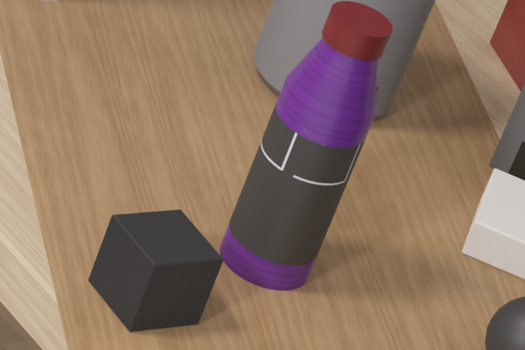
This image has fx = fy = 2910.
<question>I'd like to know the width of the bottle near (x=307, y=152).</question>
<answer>0.04 metres.</answer>
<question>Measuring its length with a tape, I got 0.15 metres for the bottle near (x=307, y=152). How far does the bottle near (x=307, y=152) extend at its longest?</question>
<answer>0.15 metres.</answer>
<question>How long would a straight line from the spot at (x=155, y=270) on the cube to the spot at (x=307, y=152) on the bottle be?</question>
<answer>0.1 metres.</answer>
